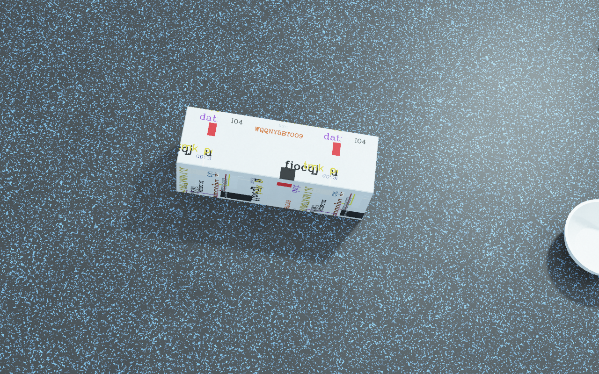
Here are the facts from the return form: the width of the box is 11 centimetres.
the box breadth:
11 centimetres
